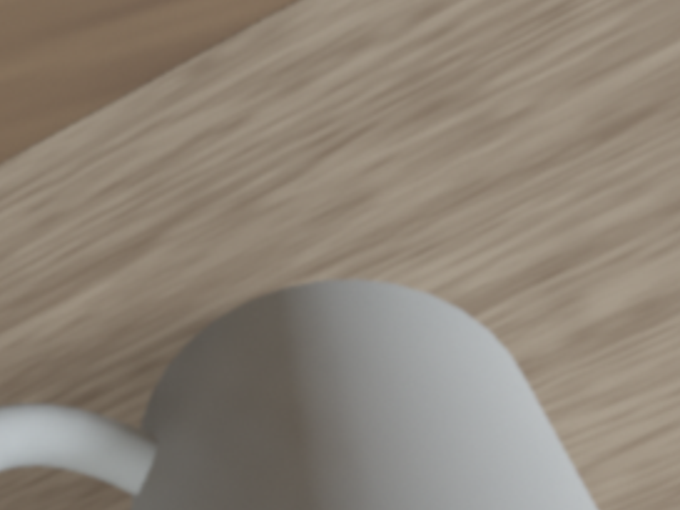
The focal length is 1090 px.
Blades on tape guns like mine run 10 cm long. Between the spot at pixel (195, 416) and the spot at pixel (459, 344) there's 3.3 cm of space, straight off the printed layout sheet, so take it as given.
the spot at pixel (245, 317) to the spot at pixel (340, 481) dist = 4.1 cm
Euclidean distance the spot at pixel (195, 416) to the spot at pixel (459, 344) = 3.3 cm
